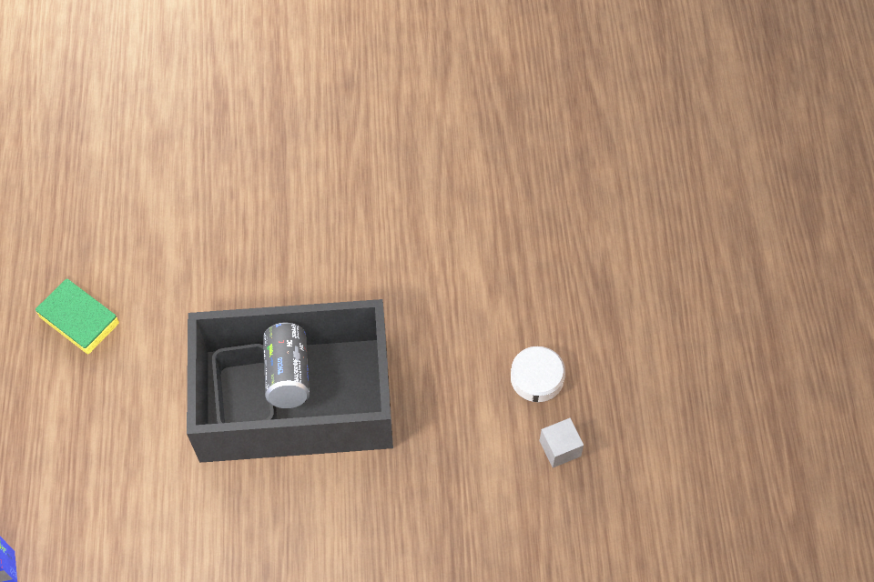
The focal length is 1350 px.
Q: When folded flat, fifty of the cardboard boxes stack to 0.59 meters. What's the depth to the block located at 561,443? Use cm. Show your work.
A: Actual size ≈ 5.7 cm
Endpoints: (544, 450), (578, 435)
Size in the image = √((578 − 544)² + (450 − 435)²) = 37 px
Depth = focal length × actual size ÷ size in the image = 1350 × 5.7 ÷ 37 = 208.0 cm
